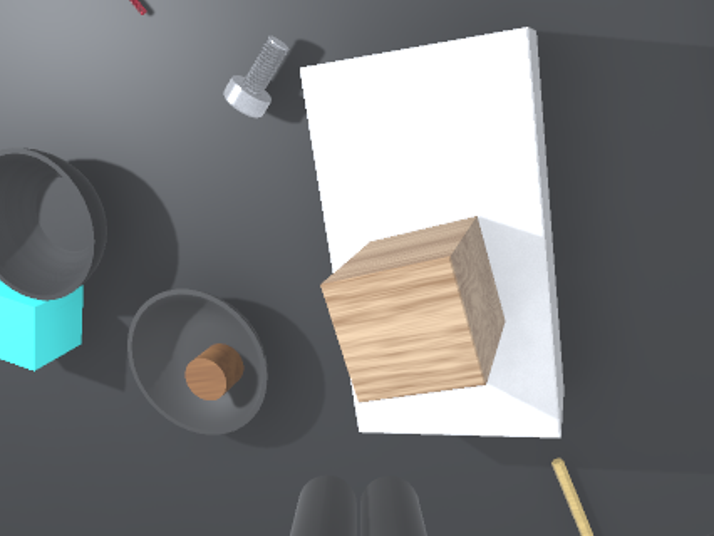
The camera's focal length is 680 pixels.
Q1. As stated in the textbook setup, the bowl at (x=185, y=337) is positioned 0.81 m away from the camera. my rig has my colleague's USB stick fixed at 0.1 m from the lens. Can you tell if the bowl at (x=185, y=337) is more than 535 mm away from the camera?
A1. Yes.

